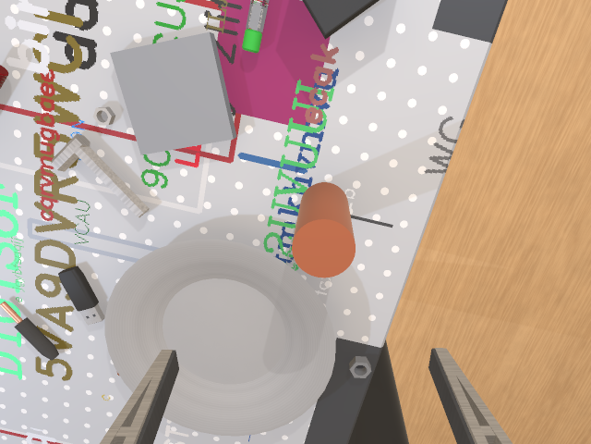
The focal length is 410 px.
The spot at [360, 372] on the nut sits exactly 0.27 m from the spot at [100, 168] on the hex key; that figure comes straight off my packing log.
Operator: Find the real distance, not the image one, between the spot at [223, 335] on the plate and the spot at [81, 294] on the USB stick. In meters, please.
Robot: ~0.123 m
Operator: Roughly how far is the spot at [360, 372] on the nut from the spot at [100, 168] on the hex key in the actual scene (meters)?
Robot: 0.27 m
